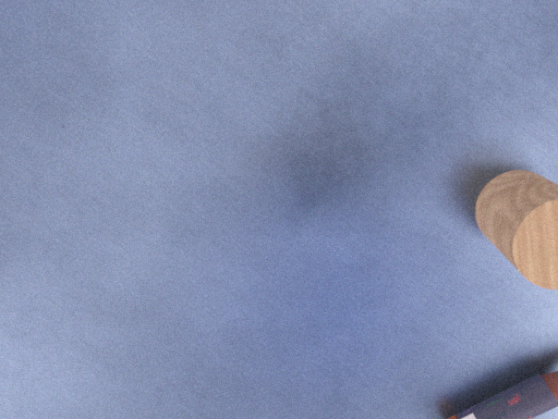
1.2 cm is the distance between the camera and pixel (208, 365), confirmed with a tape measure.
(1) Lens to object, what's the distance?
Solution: 1.2 cm can't be right. It looks like about 30 cm.
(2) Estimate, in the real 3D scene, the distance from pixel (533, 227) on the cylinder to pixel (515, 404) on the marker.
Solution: ~11.9 cm
